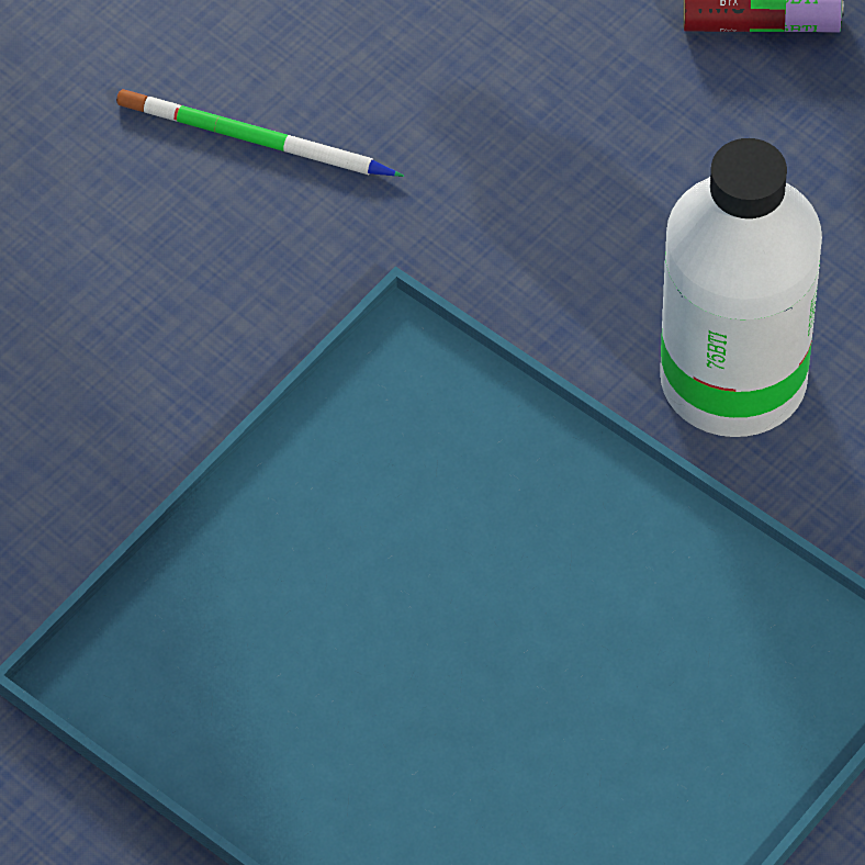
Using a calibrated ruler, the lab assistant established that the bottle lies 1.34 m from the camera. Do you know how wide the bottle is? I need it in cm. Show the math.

Distance ≈ 134.0 cm (given)
Edge pixels: (664, 283), (816, 291)
Apparent size = √((816 - 664)² + (291 - 283)²) = 152 px
Focal length ≈ 4140 px
Physical size = distance × apparent size / focal length = 134.0 × 152 / 4140 = 4.9 cm
